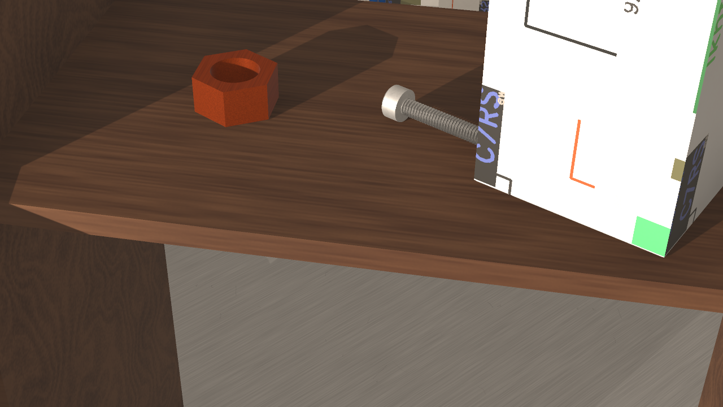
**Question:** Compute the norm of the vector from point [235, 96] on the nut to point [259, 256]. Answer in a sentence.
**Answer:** They're about 39.1 cm apart.

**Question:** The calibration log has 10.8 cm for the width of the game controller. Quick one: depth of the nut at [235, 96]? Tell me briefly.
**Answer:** Approximately 36.5 cm.

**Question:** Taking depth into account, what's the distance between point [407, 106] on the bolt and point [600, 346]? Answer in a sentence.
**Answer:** I get 36 cm.

